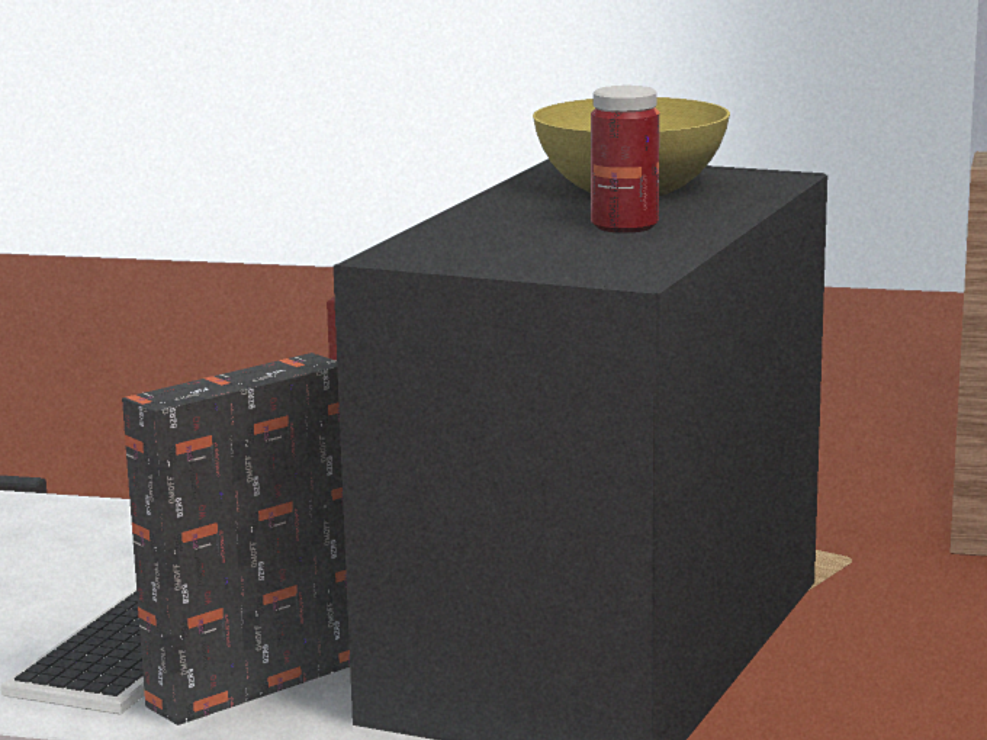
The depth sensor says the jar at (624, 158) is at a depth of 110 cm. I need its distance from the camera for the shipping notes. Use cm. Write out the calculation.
Depth ≈ 110.0 cm (from the question)
So the depth is 110.0 cm.
